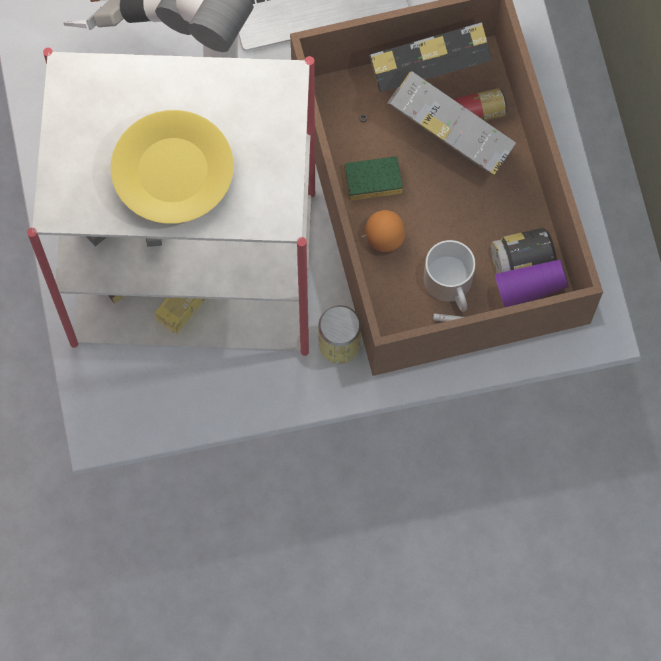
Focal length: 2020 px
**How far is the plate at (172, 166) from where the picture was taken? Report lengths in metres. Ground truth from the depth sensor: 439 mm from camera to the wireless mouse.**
approx. 3.08 m

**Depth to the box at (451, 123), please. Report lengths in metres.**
approx. 3.49 m

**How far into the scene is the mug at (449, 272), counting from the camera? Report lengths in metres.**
approx. 3.61 m

